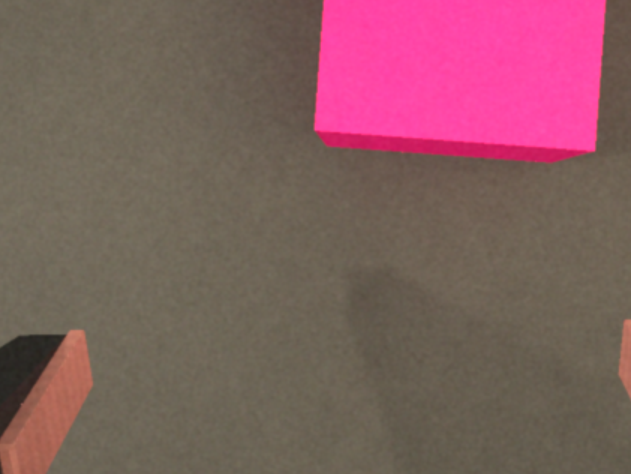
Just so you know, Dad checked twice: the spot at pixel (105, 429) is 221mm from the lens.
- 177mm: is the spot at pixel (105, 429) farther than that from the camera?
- Yep
